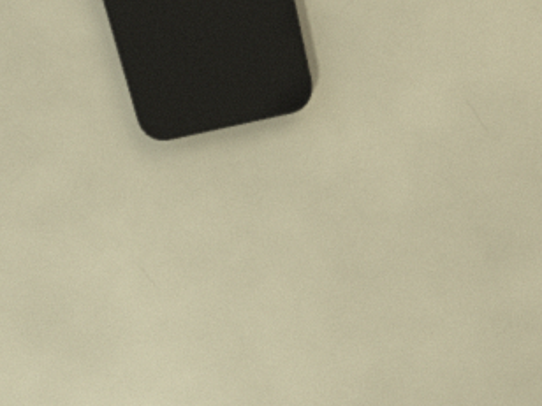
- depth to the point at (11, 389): 34.1 cm
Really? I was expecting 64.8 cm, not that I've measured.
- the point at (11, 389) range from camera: 34.1 cm
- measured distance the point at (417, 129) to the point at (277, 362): 12.2 cm
